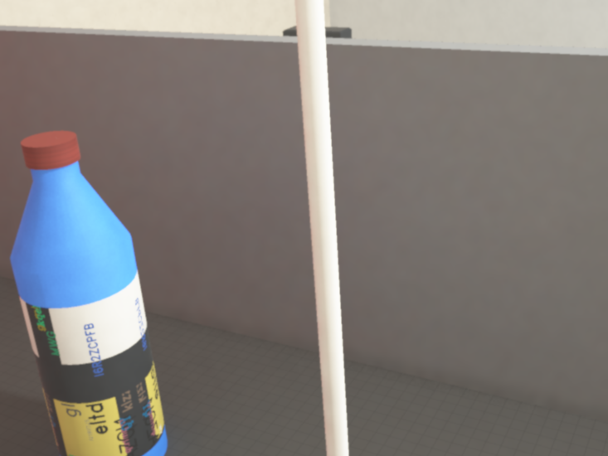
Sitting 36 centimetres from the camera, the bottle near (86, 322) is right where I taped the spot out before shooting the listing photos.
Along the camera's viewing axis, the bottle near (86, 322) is 36 centimetres out.
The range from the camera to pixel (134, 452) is 39.6 centimetres.
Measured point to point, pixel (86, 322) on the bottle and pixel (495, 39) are 252.1 centimetres apart.
